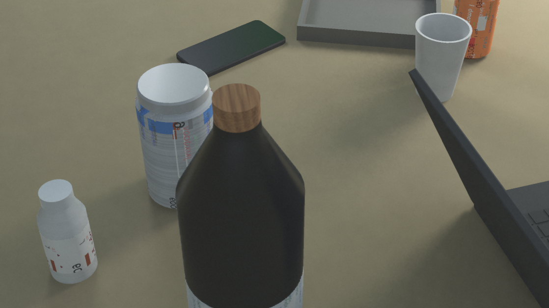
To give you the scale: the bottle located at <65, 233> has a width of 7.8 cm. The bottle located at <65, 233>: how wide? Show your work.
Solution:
Actual span ≈ 7.8 cm, as given
No estimate is needed, so the answer is 7.8 cm.
